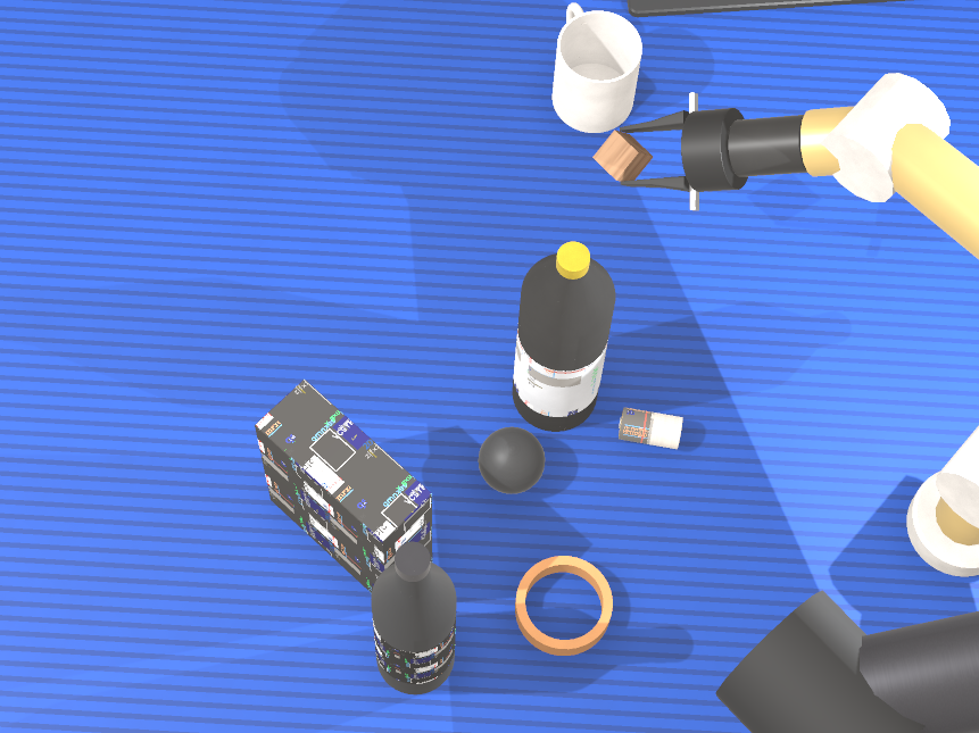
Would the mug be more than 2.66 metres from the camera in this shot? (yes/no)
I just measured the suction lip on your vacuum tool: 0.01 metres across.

No.

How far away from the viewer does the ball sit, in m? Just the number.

1.99

